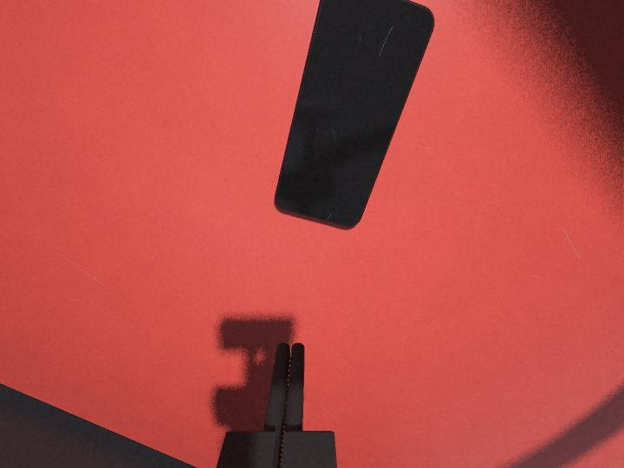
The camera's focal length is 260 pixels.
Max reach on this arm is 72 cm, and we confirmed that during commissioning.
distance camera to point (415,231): 23.8 cm
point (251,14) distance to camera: 17.5 cm
